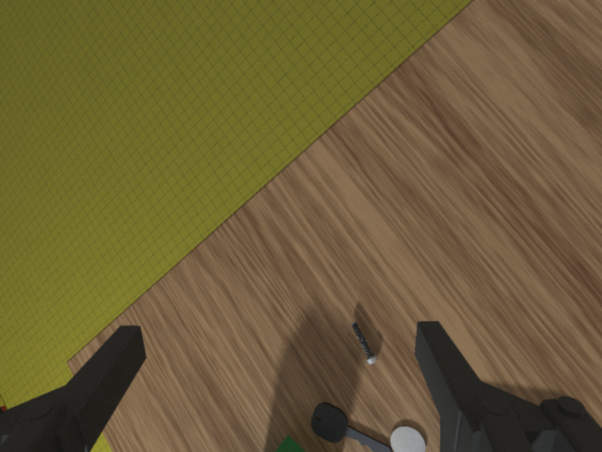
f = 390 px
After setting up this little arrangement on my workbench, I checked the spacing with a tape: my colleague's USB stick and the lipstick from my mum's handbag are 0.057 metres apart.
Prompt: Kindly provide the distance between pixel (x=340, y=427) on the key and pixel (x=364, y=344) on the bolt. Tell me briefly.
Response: 0.066 metres or so.

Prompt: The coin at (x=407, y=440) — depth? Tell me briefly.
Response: Close to 0.257 metres.

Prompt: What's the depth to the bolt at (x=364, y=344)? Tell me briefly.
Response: Approximately 0.262 metres.

